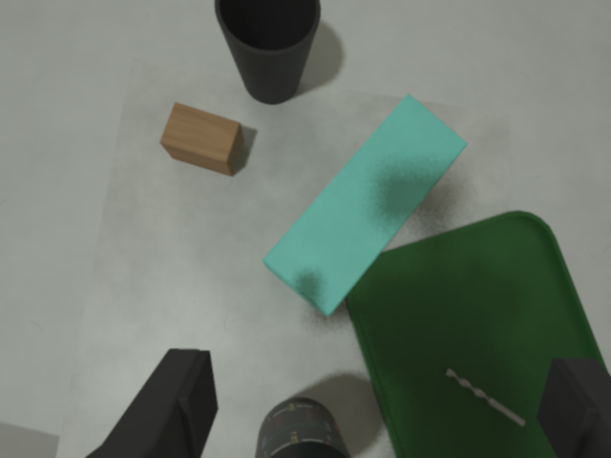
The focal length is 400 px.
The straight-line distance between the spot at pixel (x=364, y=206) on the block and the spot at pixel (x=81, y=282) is 9 in.
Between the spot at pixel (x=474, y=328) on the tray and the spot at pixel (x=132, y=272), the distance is 11 in.
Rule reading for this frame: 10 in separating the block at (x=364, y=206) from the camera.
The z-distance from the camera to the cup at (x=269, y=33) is 13 in.
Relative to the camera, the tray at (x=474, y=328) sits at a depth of 13 in.
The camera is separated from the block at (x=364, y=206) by 10 in.
